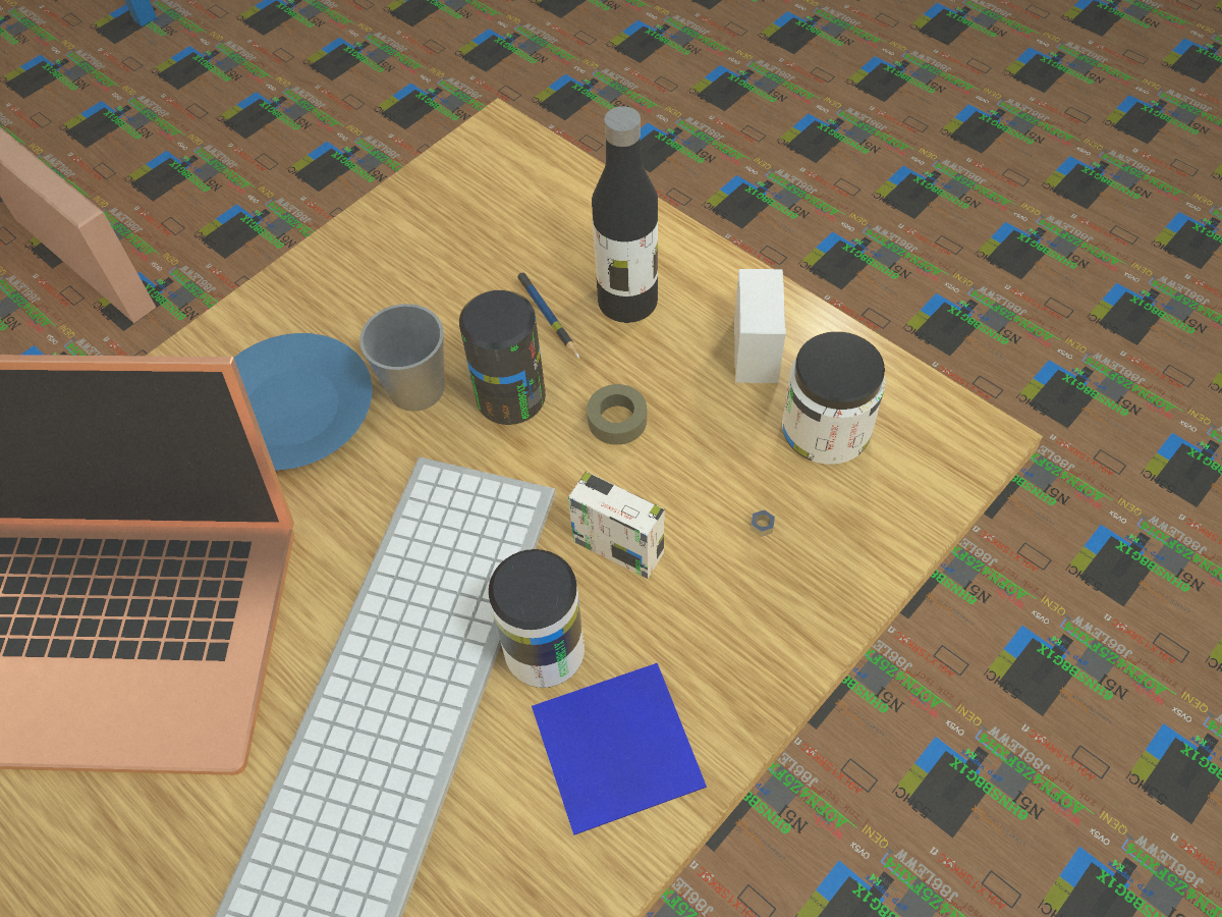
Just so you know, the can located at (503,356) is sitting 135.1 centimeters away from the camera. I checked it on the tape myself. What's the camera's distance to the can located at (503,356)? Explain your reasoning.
Distance ~ 135.1 cm, as given
No estimate is needed, so the answer is 135.1 cm.
